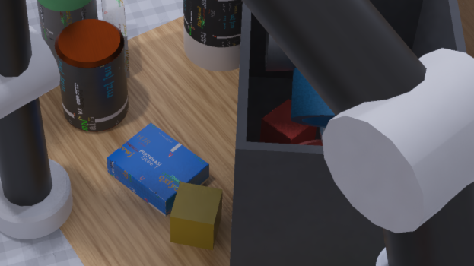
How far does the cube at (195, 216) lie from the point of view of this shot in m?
about 0.974 metres
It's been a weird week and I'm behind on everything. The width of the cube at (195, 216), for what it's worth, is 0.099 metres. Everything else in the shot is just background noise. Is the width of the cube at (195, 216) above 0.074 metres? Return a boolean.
true
